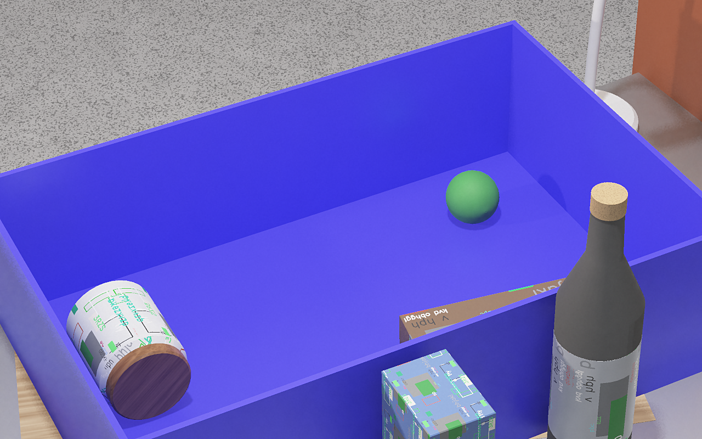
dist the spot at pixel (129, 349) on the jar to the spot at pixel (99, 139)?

about 1.53 m

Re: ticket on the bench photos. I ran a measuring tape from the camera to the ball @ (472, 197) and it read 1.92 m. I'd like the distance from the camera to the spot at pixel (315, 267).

about 1.91 m

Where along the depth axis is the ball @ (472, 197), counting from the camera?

1.92 m

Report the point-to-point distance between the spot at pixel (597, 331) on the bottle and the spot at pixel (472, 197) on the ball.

about 0.4 m

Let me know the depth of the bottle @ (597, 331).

about 1.55 m

